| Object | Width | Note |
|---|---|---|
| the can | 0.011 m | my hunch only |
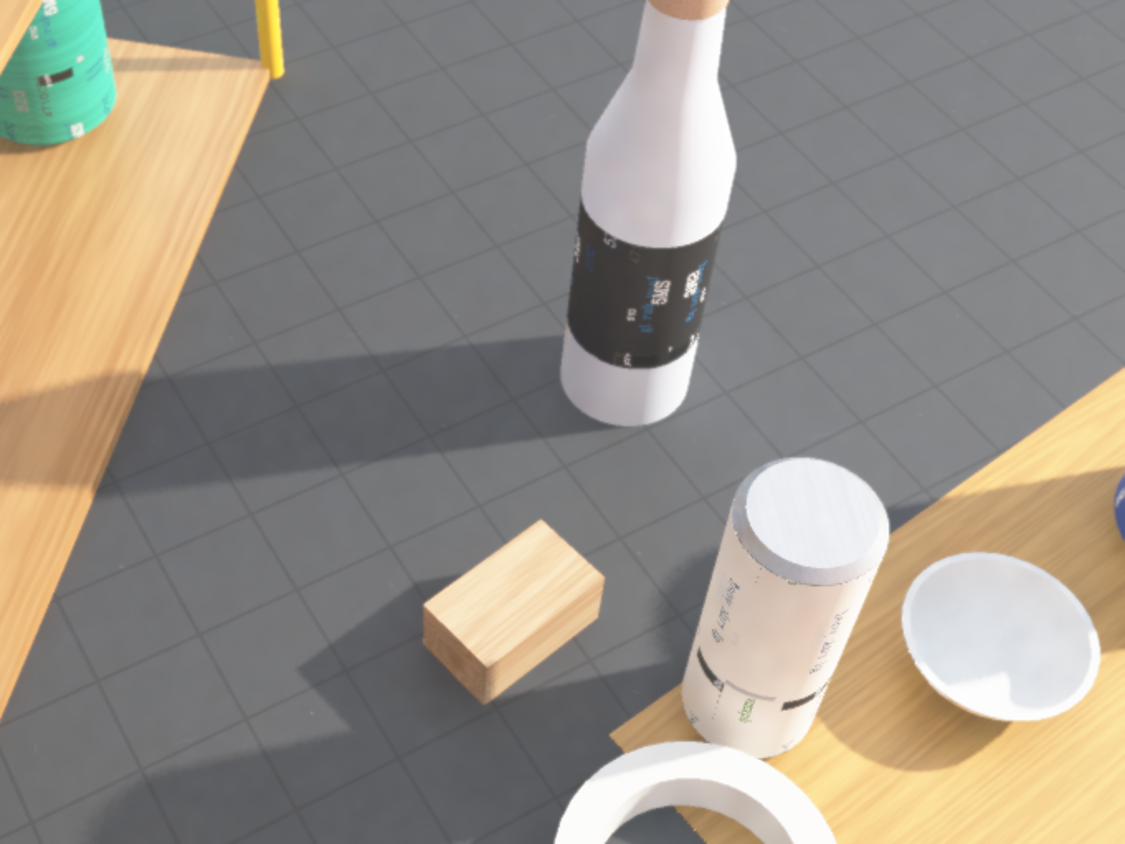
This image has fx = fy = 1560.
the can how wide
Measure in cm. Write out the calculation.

Distance ≈ 54.9 cm
Edge pixels: (711, 584), (851, 629)
Apparent size = sqrt((851 - 711)^2 + (629 - 584)^2) = 147 px
True size = distance * apparent size / focal length = 54.9 * 147 / 1560 = 5.2 cm
